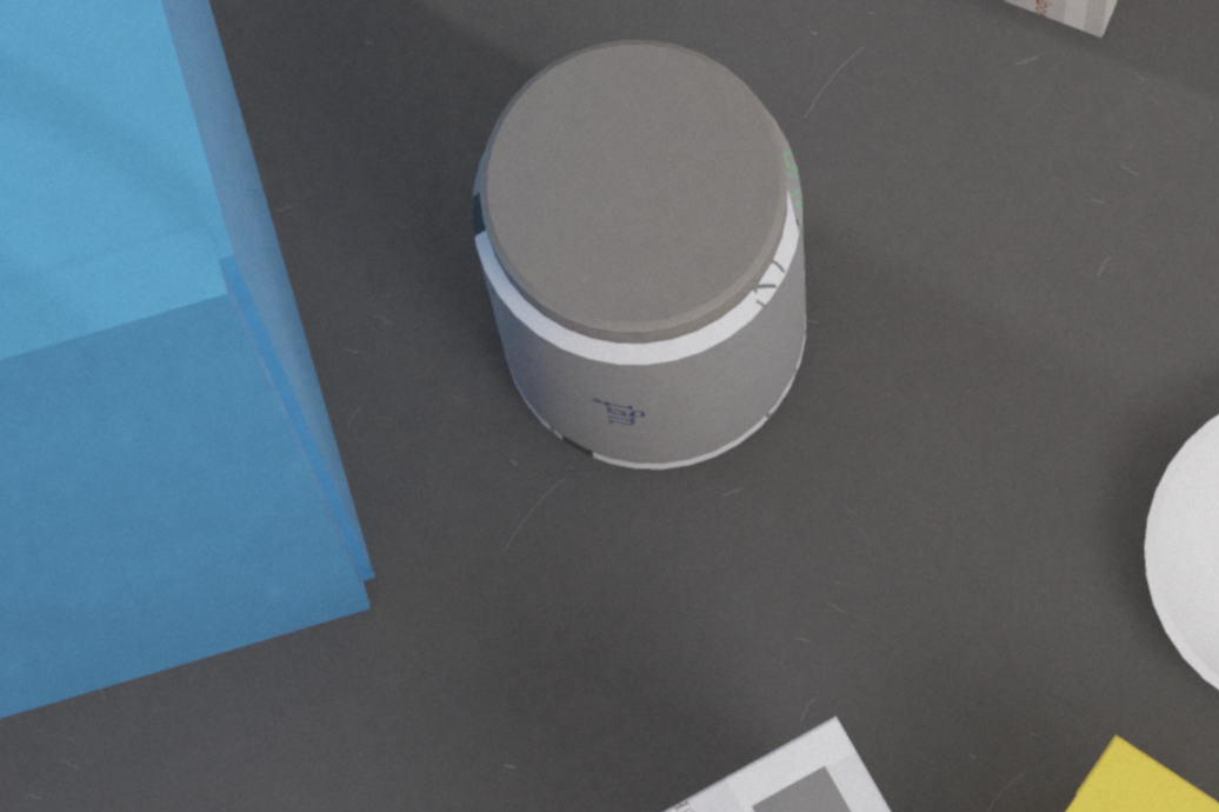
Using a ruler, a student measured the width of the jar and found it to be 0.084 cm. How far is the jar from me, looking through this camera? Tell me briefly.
About 1.188m from the camera.
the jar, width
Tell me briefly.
About 0.084m, going by the photo. Is 0.084 cm a typo?
